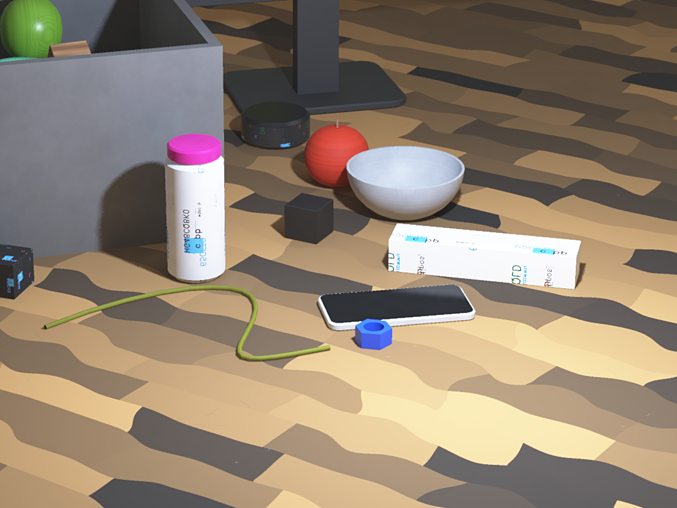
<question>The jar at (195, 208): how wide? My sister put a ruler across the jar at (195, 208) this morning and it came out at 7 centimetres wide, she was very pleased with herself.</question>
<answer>7 centimetres.</answer>
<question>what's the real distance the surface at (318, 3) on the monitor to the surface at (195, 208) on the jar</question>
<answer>~70 centimetres.</answer>
